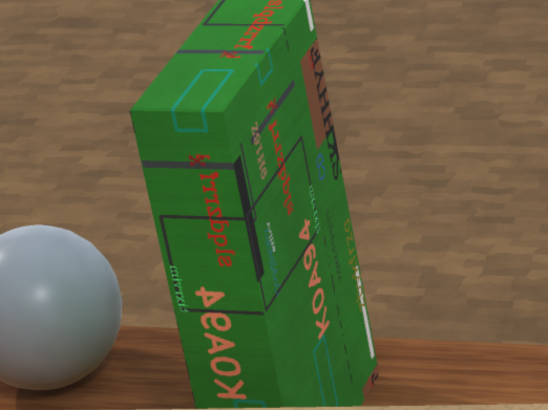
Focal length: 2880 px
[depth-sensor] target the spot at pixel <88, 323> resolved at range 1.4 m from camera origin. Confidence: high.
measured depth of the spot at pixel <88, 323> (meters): 1.4
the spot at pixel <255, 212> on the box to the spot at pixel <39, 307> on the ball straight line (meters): 0.181
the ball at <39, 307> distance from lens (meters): 1.39
